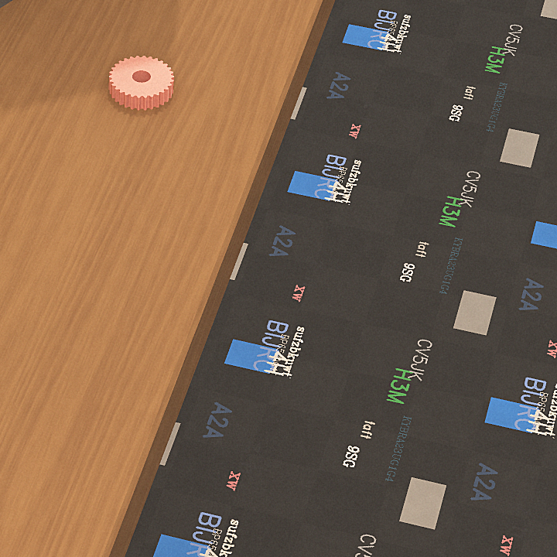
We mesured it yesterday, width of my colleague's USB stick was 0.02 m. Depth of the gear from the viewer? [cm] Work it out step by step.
Real span ≈ 2.8 cm
Opposite edges: (109, 83), (173, 83)
Span in pixels = 173 - 109 = 64 px
Focal length ≈ 2390 px
Distance = focal length · real span / span in pixels = 2390 · 2.8 / 64 = 104.6 cm
